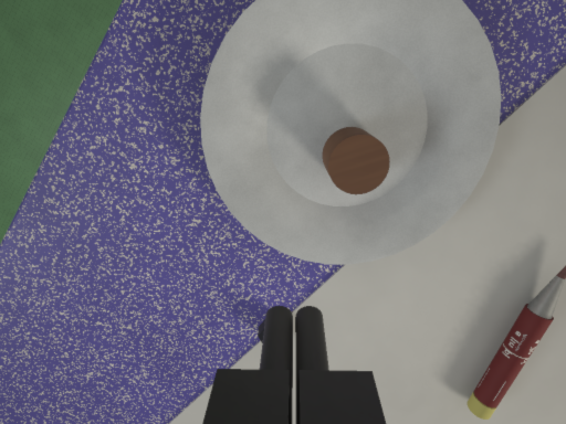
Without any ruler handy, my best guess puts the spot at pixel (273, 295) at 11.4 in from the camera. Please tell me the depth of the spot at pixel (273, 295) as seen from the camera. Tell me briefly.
10.4 in, roughly.
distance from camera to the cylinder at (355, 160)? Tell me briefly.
About 7.6 in.
